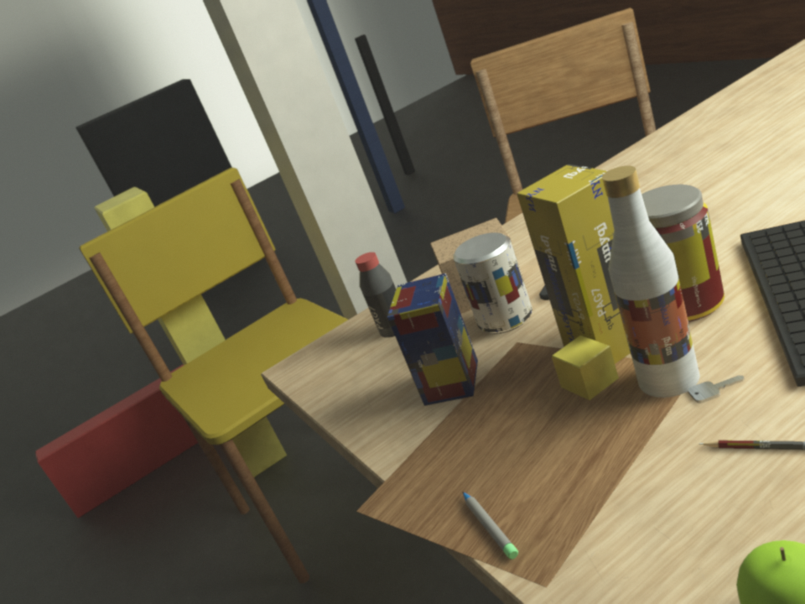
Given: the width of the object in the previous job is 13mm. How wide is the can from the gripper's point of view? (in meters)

Maybe 0.072 m.

